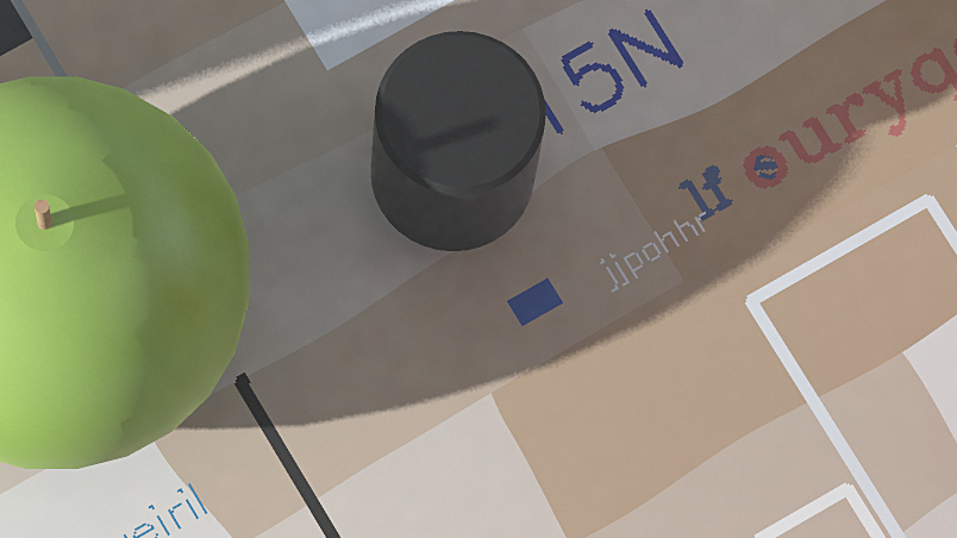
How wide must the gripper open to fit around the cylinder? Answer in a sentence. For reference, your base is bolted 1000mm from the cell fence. The span of the cylinder from edge to edge is 30mm.
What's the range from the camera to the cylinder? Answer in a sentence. The camera sees the cylinder at a depth of 831mm.
